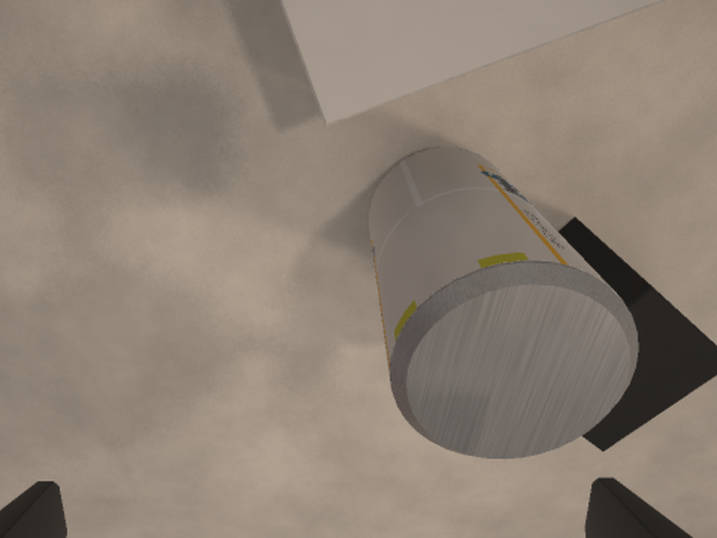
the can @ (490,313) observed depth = 13.1 centimetres
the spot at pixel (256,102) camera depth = 22.3 centimetres
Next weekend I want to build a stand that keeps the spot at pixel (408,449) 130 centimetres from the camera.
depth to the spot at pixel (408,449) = 31.9 centimetres
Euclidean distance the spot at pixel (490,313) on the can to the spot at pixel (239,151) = 14.8 centimetres
